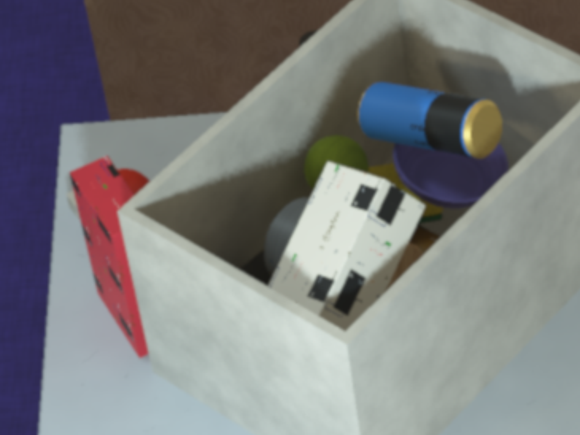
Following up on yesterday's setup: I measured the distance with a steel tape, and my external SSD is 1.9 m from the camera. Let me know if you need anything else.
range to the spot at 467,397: 2.7 m
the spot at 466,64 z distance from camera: 2.7 m
